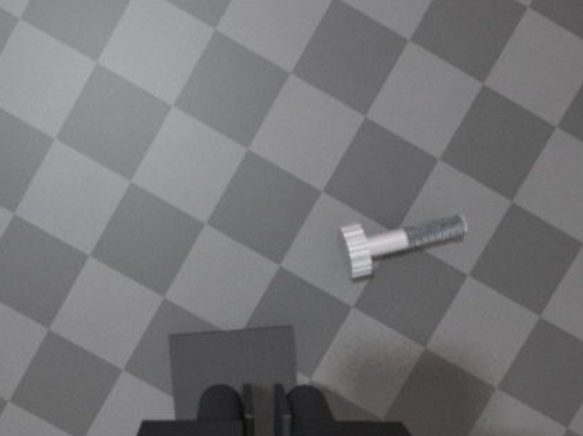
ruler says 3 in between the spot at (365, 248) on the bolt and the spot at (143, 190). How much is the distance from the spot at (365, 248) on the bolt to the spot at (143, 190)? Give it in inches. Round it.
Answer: 3 in.
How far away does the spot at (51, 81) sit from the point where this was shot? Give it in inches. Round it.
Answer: 7 in.
